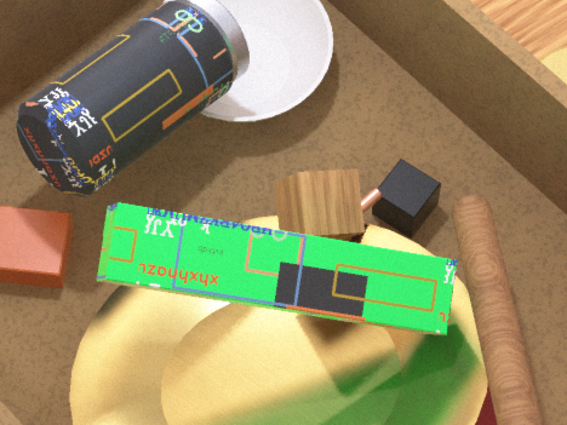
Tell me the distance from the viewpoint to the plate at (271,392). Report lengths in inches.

47.4 in

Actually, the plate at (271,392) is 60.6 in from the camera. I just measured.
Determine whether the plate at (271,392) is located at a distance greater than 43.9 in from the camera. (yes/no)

yes

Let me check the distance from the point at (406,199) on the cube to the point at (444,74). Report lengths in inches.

4.8 in

